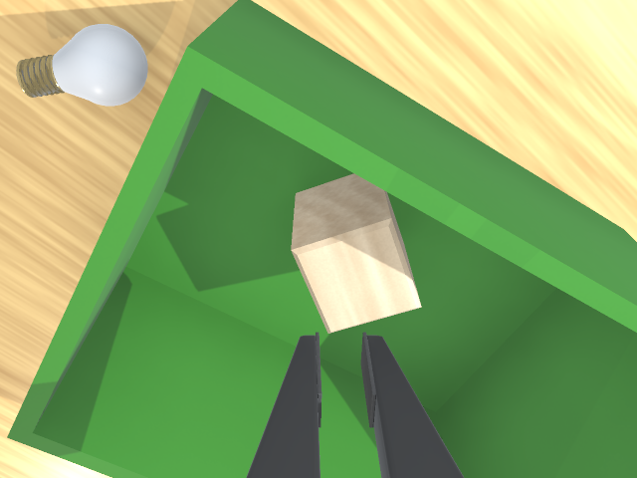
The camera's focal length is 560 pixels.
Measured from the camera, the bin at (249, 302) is 22.7 centimetres away.
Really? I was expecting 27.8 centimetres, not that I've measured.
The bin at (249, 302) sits 22.7 centimetres from the camera.
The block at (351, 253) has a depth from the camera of 16.5 centimetres.
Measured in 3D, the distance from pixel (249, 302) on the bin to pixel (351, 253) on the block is 7.5 centimetres.
